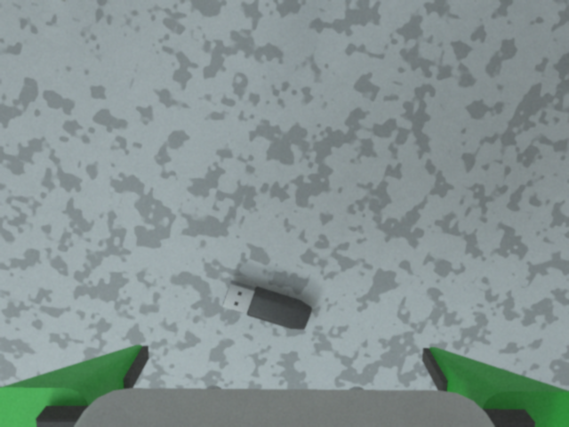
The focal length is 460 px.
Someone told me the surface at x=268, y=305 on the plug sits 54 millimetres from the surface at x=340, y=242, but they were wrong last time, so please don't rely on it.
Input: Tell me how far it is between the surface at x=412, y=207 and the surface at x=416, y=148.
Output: approximately 27 millimetres
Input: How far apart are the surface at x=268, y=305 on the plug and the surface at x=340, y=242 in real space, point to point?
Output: approximately 44 millimetres
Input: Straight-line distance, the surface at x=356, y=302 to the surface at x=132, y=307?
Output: approximately 107 millimetres
